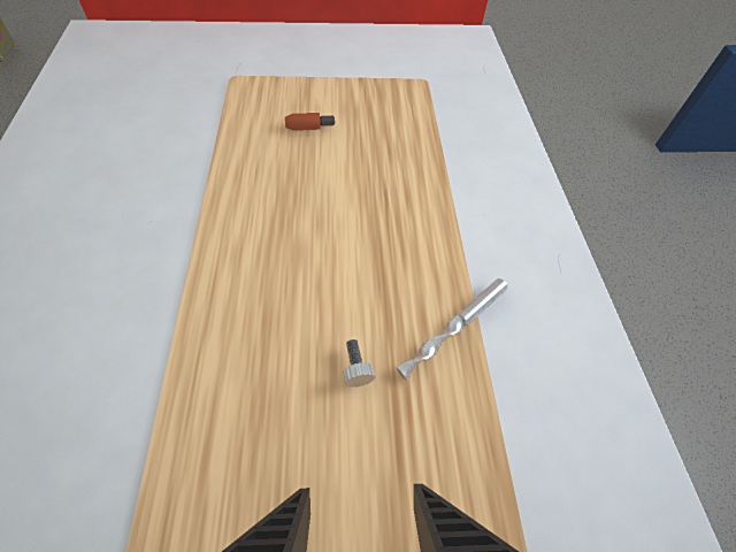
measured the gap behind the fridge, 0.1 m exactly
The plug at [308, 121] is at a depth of 0.42 m.
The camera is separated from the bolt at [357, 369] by 0.28 m.
